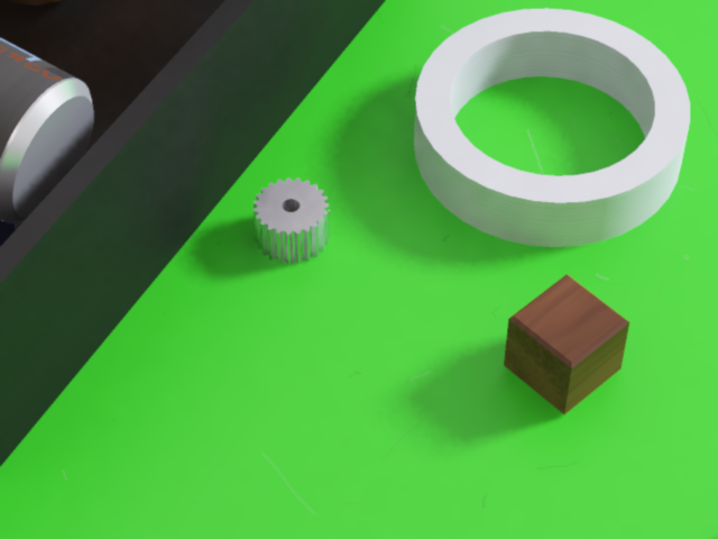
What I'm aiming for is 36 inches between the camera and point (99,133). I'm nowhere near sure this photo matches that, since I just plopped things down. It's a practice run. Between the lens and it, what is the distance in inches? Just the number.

27

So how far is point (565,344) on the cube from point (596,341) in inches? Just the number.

0.4

